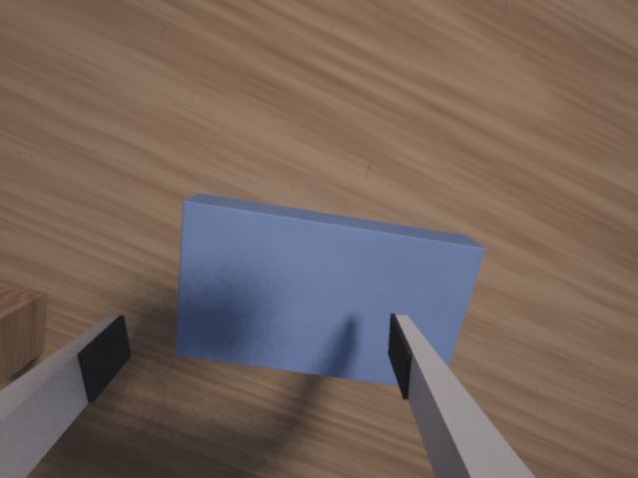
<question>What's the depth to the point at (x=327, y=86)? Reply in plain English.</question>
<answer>0.154 m.</answer>
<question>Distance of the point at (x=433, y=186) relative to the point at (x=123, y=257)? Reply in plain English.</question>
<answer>Approximately 0.159 m.</answer>
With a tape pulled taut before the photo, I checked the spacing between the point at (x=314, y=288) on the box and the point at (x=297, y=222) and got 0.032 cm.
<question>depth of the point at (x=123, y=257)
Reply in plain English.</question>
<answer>It's roughly 0.178 m from the lens.</answer>
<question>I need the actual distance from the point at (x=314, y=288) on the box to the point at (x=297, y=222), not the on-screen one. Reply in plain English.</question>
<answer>That 0.032 cm doesn't fit this picture. I'd estimate 0.032 m.</answer>
